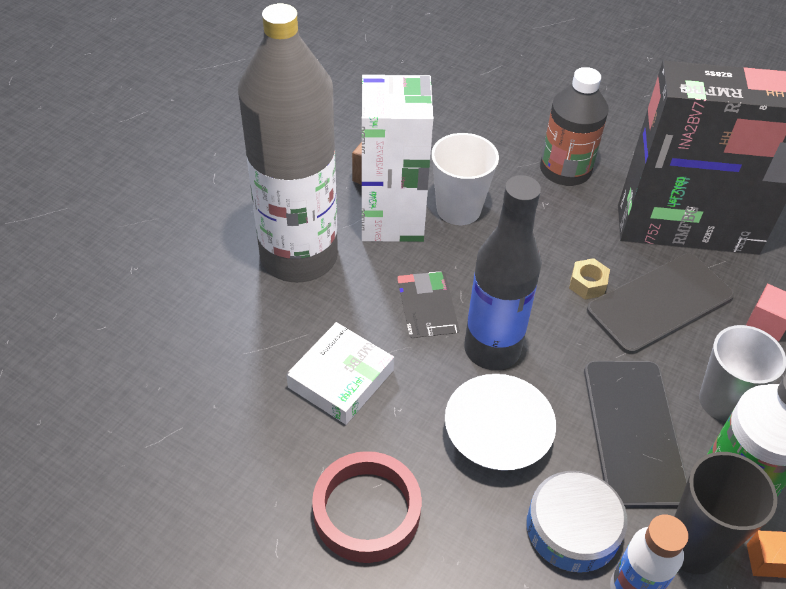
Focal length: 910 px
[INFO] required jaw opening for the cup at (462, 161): 6.6 cm
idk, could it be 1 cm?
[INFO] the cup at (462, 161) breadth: 6.6 cm
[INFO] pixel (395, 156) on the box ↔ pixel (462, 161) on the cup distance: 14.1 cm
